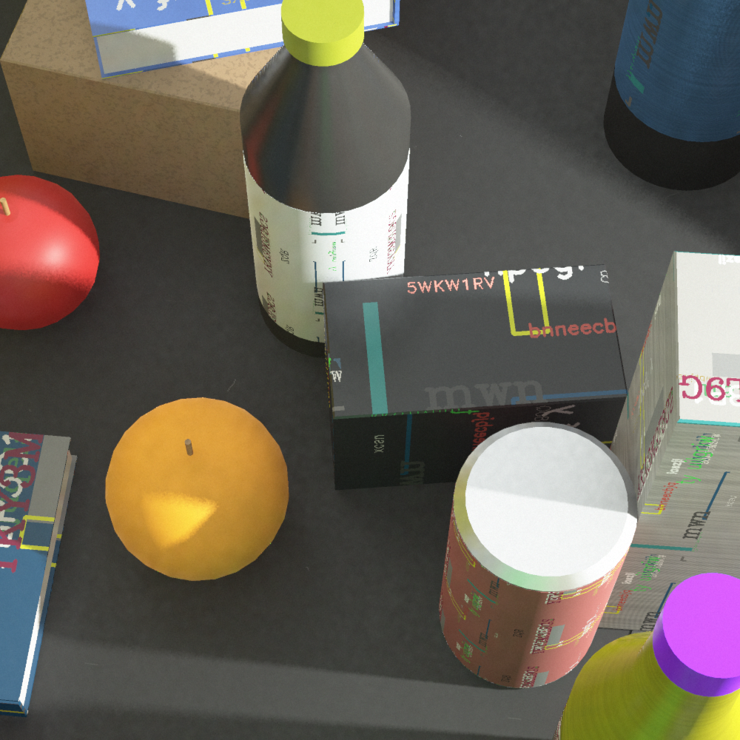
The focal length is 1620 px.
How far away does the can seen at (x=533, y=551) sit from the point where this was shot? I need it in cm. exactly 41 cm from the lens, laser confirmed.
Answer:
41 cm.
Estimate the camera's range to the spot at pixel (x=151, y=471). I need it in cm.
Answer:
Around 46.3 cm.
